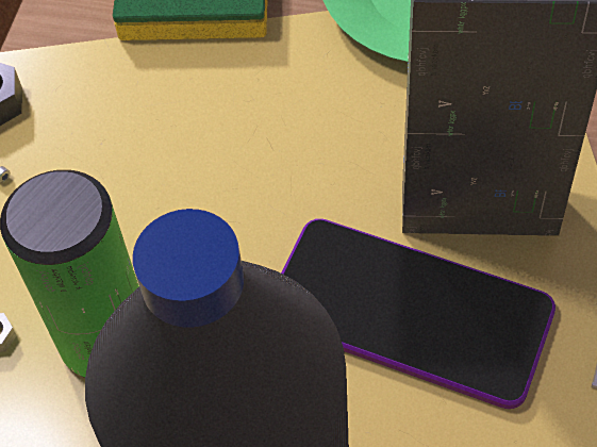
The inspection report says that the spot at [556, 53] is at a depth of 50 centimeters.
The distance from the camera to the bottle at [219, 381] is 32 centimeters.
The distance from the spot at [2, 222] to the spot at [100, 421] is 18 centimeters.
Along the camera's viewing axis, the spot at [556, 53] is 50 centimeters out.
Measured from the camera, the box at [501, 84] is 52 centimeters away.
